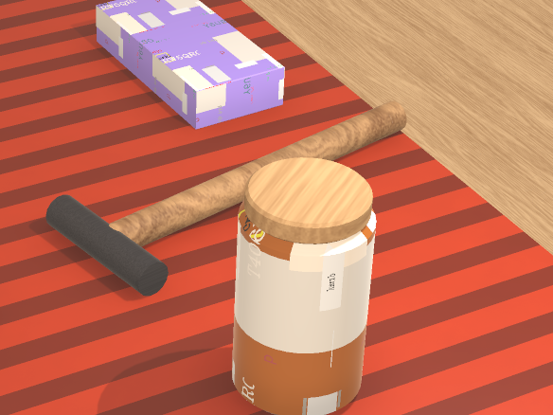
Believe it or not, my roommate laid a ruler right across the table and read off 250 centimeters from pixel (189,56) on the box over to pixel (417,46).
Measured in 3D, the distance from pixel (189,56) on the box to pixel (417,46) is 250 centimeters.
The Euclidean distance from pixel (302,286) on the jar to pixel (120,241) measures 27 centimeters.
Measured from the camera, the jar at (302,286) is 132 centimeters away.
